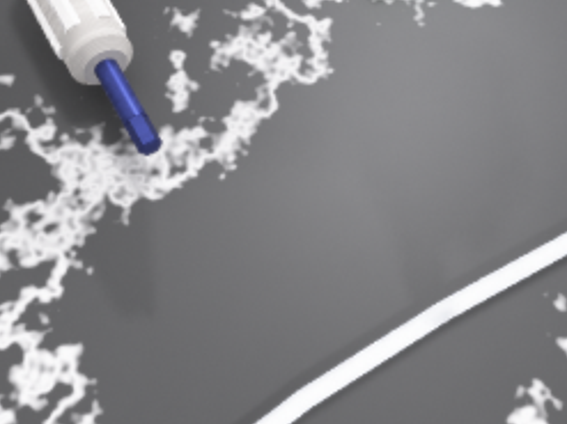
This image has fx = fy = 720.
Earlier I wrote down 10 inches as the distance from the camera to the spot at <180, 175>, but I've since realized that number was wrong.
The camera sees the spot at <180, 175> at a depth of 8.8 inches.
